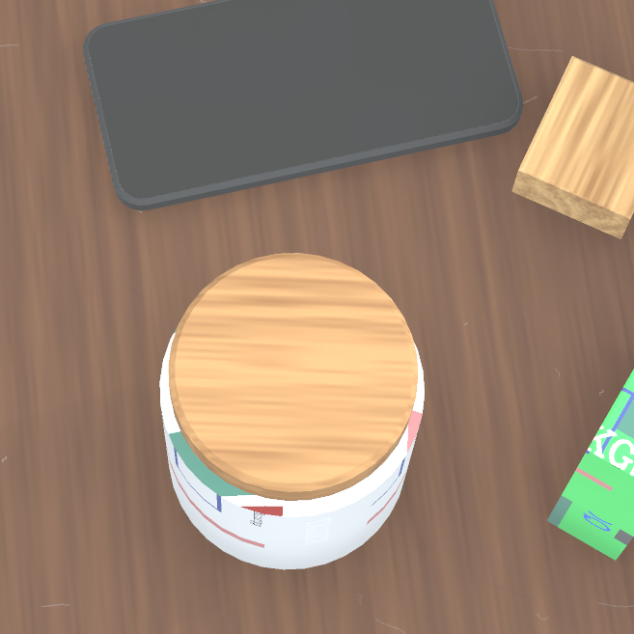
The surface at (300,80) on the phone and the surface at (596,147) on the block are 10.8 centimetres apart.
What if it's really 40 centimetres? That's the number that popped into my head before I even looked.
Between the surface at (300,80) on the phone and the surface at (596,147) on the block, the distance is 10.8 centimetres.
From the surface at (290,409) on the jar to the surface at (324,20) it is 19.8 centimetres.
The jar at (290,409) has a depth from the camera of 63.8 centimetres.
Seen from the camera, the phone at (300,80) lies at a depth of 77.4 centimetres.
